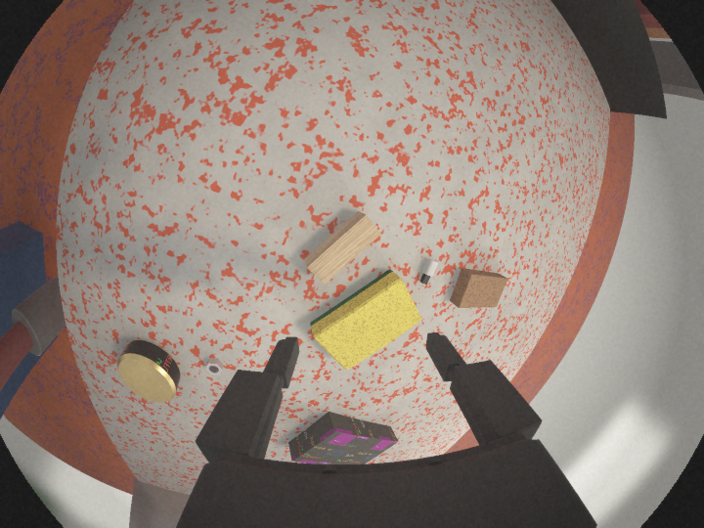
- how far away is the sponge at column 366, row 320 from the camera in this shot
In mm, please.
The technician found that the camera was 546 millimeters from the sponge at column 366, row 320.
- 546 millimeters
